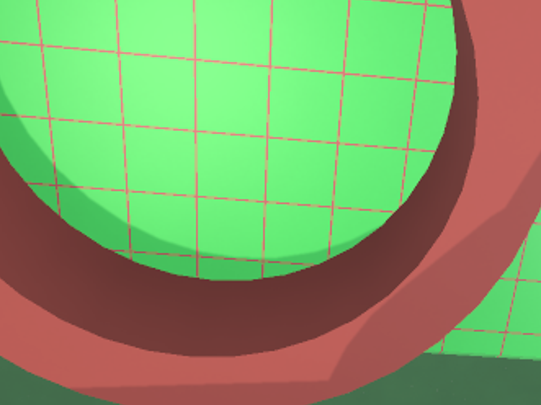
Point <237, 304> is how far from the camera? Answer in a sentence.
The range from the camera to point <237, 304> is 0.139 m.
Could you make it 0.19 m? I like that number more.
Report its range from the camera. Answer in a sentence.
Relative to the camera, point <237, 304> sits at a depth of 0.139 m.
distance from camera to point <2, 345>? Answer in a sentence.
Relative to the camera, point <2, 345> sits at a depth of 0.127 m.
